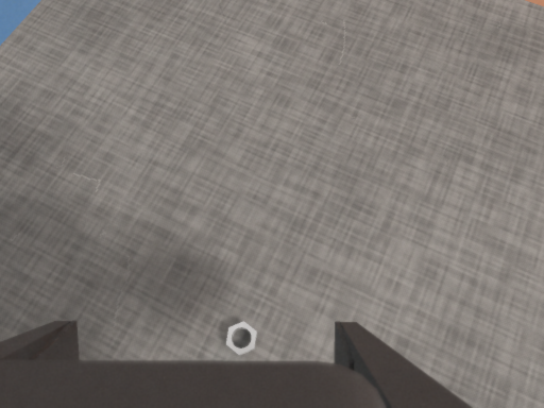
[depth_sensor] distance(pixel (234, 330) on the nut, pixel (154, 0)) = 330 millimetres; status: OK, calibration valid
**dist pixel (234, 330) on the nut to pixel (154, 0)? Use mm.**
330 millimetres

